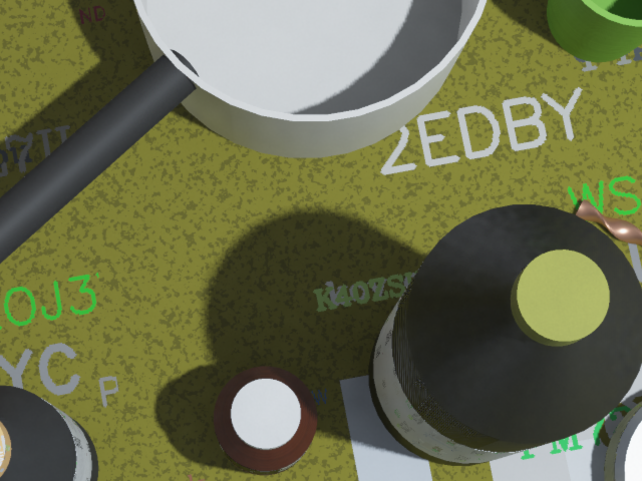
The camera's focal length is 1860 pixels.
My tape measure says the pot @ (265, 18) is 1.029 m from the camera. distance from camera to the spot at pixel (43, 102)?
1.022 m

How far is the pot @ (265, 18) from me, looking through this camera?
1.029 m

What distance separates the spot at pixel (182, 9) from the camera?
1.028 m

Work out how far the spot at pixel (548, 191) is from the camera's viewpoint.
1.024 m

